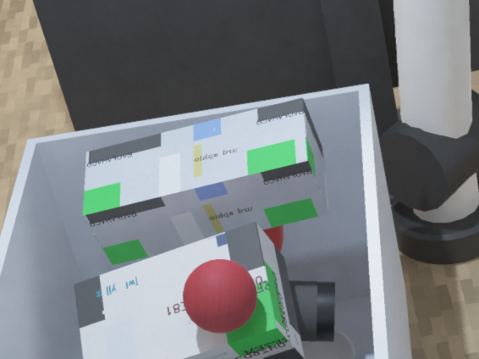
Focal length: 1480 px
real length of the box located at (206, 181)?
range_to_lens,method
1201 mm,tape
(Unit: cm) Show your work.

Distance from the camera = 120.1 cm (your figure)
Opposite edges: (83, 213), (323, 153)
Size in the image = sqrt((323 - 83)^2 + (213 - 153)^2) = 247 px
True size = distance from the camera * size in the image / focal length = 120.1 * 247 / 1480 = 20.0 cm
